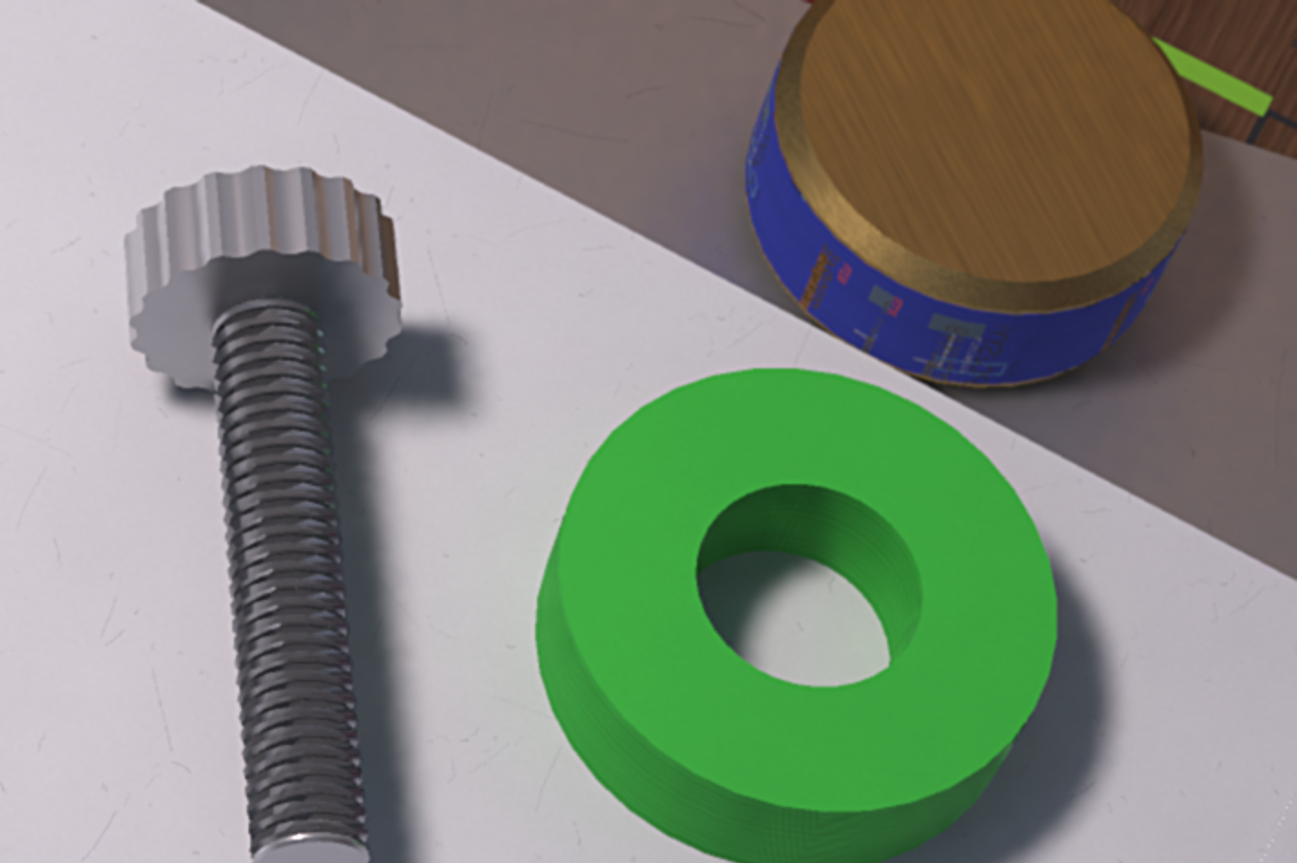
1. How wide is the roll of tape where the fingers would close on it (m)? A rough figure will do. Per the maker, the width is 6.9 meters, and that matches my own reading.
That 6.9 meters doesn't fit this picture. I'd estimate 0.07 meters.
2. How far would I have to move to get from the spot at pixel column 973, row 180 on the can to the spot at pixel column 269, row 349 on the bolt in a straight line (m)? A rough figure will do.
Around 0.27 meters.
